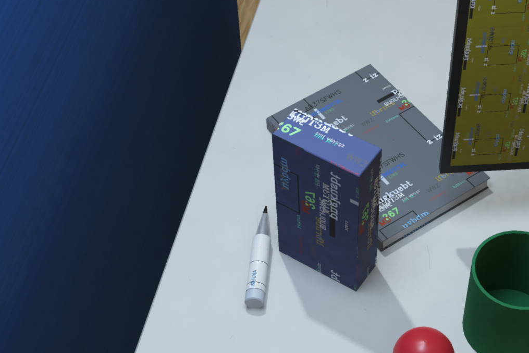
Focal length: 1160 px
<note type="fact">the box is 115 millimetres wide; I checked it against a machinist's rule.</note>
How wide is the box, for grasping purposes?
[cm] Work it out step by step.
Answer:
Real span = 11.5 cm (given)
So the width is 11.5 cm.
